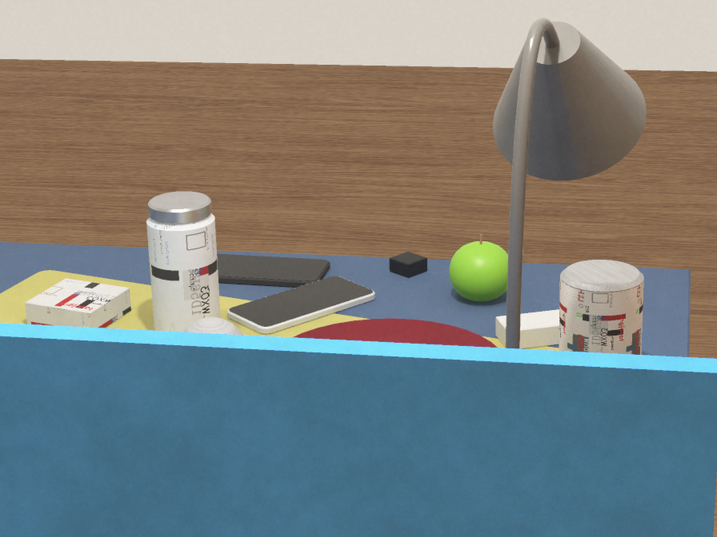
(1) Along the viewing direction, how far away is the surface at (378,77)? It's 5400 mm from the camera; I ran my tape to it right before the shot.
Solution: 5400 mm.
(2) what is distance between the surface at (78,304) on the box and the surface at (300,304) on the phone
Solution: Approx. 203 mm.
